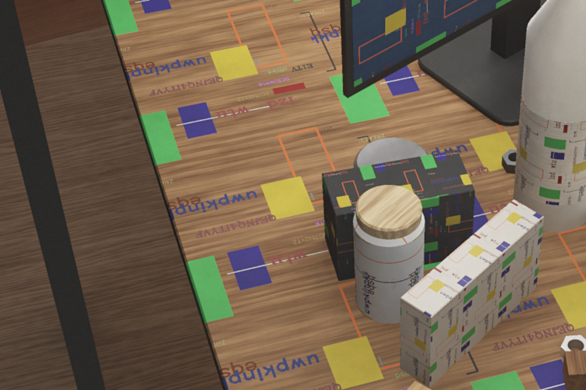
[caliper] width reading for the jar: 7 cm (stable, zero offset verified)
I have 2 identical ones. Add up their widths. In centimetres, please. 14 cm.
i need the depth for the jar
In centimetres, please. Roughly 144 cm.
